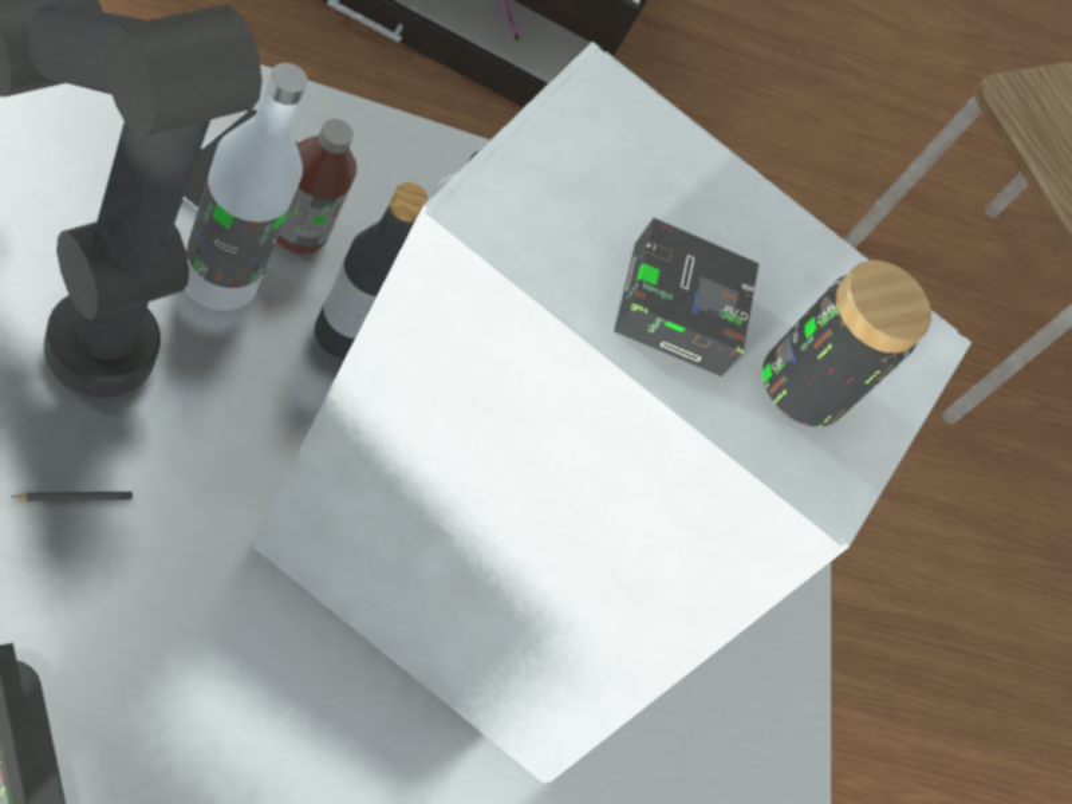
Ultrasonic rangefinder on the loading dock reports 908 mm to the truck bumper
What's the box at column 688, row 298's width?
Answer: 82 mm.
